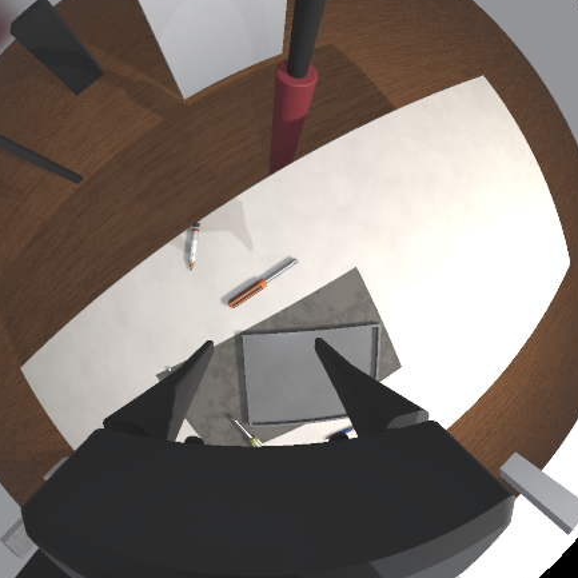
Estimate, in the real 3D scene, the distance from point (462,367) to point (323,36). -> approx 195.9 cm
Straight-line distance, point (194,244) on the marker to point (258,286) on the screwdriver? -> Approximately 13.3 cm.
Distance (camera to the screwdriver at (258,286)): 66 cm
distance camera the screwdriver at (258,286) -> 66 cm.
